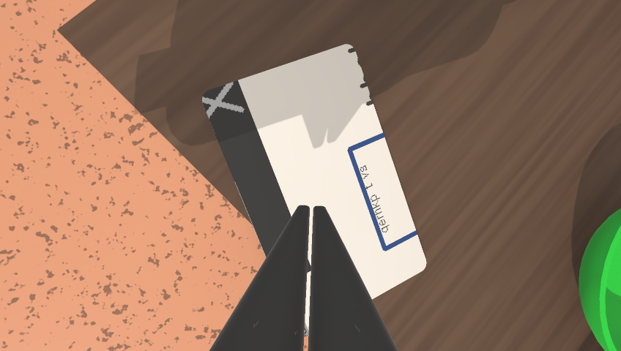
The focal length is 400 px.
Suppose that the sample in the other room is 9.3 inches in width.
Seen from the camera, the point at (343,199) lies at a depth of 5.4 inches.
